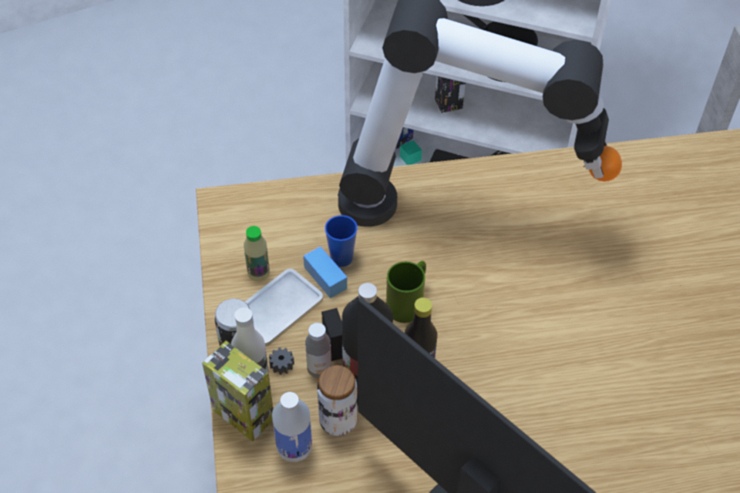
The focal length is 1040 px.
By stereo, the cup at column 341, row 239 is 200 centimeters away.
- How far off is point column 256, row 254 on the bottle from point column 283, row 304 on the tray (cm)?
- ~11 centimeters
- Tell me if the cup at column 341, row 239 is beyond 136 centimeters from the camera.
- Yep
